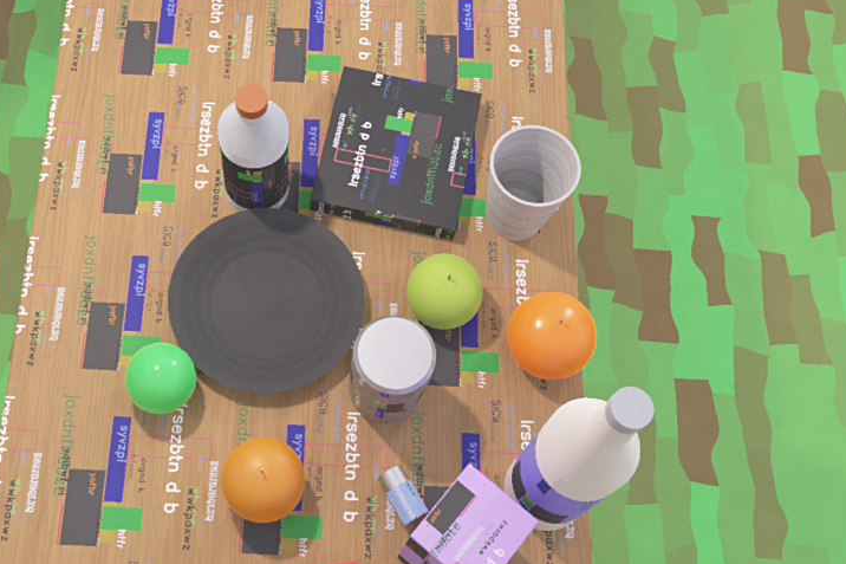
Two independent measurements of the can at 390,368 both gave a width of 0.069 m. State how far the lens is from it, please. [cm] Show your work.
Actual span ≈ 6.9 cm (from the question)
Edge pixels: (352, 356), (427, 381)
Span in the image = √((427 - 352)² + (381 - 356)²) = 79 px
Focal length ≈ 1130 px
Depth = focal length × actual span / span in the image = 1130 × 6.9 / 79 = 98.7 cm
